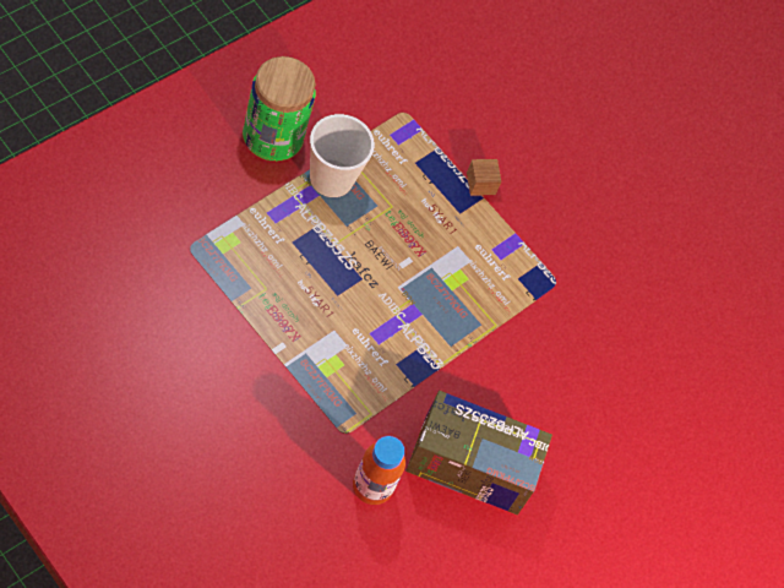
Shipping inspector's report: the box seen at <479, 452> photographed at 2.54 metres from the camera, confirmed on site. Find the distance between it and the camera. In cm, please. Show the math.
Depth = 254.0 cm (given)
There's nothing to calculate: the depth is 254.0 cm.
